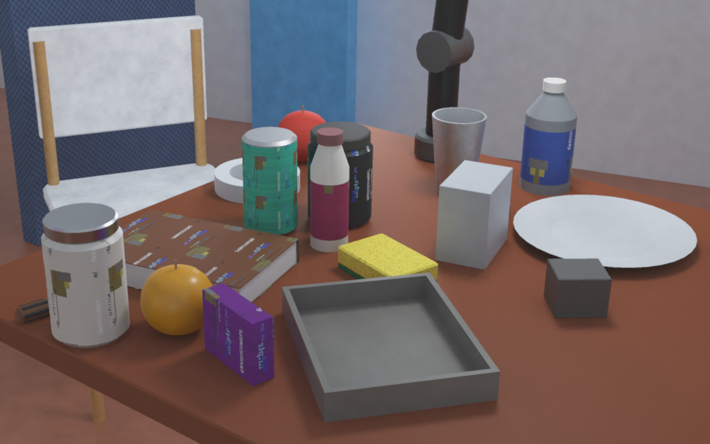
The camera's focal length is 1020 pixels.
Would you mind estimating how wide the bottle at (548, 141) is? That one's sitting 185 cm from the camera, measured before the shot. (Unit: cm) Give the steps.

Distance = 185.0 cm (from the question)
Endpoints: (524, 134), (574, 139)
Size in the image = √((574 - 524)² + (139 - 134)²) = 50 px
True size = distance × size in the image / focal length = 185.0 × 50 / 1020 = 9.1 cm
